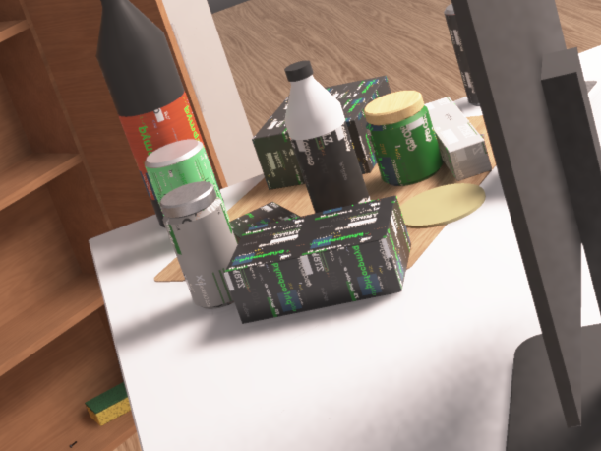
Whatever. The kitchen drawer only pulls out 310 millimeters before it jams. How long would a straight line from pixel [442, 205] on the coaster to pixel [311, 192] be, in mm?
152 millimeters

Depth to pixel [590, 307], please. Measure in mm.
1220 millimeters

